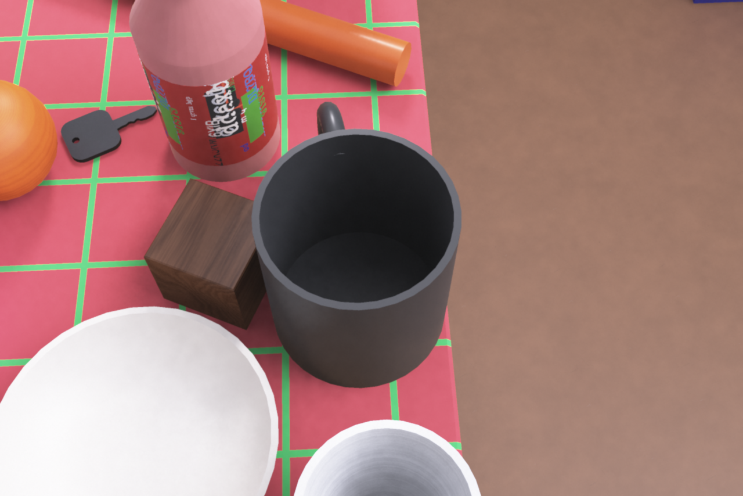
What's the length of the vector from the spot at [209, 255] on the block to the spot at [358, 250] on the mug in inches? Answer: 3.1 inches
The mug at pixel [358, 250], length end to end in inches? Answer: 4.6 inches
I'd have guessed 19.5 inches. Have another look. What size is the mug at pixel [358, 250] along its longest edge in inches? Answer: 4.6 inches
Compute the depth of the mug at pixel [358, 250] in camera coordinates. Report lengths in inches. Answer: 17 inches
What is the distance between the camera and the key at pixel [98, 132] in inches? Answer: 18.4 inches
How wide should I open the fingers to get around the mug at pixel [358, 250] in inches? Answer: 3.1 inches
